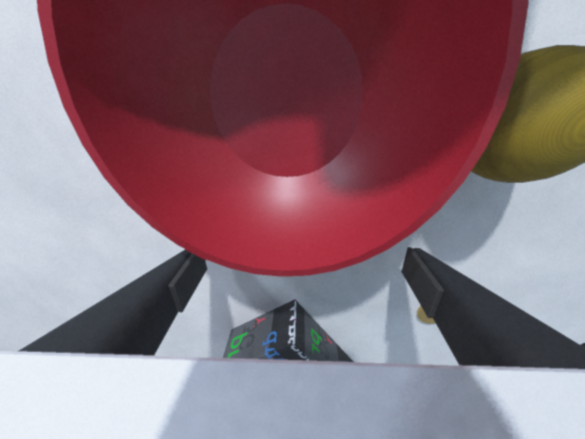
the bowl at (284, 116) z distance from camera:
9.2 cm
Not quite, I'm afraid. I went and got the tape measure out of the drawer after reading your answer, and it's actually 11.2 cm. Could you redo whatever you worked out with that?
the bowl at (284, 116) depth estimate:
11.2 cm
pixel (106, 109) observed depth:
8.2 cm
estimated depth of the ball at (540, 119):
7.3 cm
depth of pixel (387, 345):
19.8 cm
